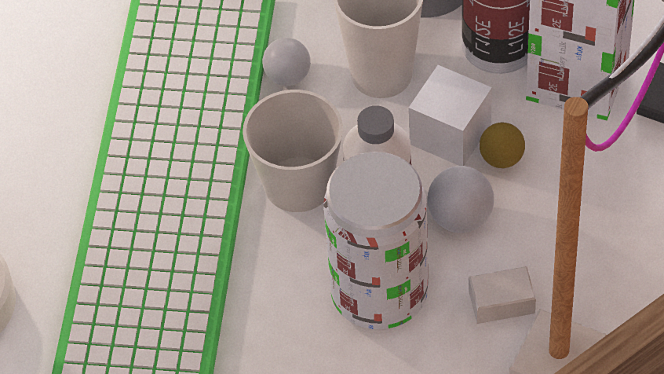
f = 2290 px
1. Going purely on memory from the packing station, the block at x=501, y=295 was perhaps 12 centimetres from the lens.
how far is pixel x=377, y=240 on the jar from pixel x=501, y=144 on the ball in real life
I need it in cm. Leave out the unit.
22
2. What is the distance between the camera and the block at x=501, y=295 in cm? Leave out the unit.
189
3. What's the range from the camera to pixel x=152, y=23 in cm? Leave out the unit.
208
